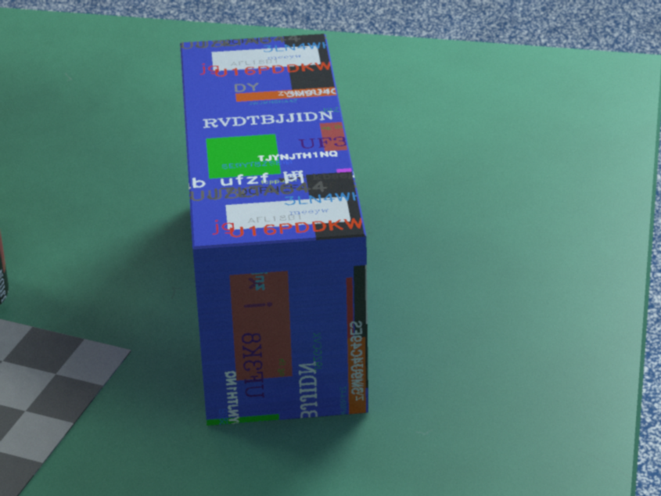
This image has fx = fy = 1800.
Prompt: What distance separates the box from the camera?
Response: 28 inches

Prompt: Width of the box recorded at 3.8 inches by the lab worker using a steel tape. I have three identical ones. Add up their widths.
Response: 11.4 inches

